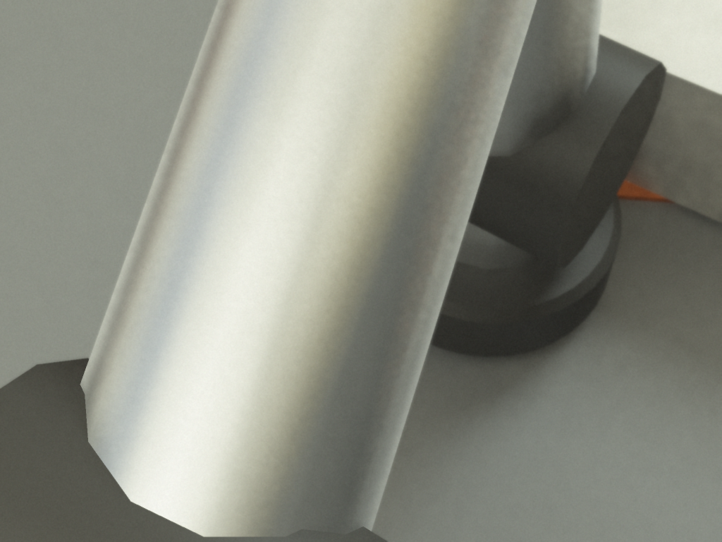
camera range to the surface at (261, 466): 22.9 centimeters
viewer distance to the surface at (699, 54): 62.3 centimeters
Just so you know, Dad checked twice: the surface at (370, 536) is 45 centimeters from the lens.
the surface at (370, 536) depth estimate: 45 centimeters
